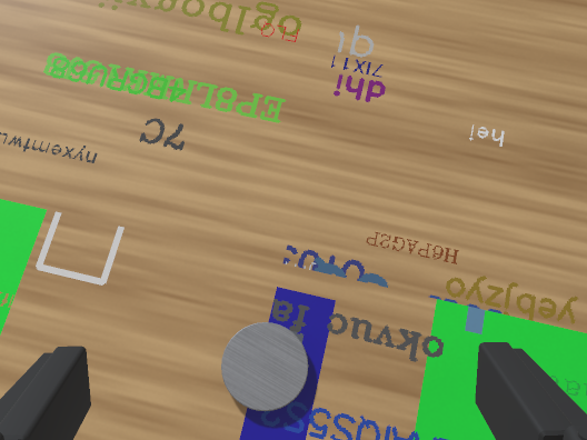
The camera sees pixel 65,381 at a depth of 11 cm.
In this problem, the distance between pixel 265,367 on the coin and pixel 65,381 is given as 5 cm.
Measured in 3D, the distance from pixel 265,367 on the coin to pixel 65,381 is 5 cm.
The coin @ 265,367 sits 15 cm from the camera.
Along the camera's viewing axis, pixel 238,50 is 18 cm out.
